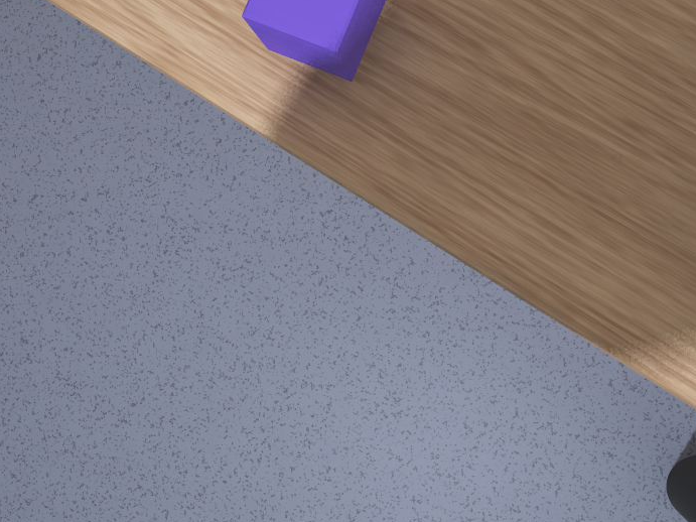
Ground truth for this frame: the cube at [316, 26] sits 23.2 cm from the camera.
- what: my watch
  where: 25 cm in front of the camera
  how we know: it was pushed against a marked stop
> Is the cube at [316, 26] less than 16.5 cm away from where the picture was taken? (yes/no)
No.
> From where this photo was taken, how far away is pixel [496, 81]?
Approx. 25.8 cm.
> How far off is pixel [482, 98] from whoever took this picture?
Approx. 25.9 cm.
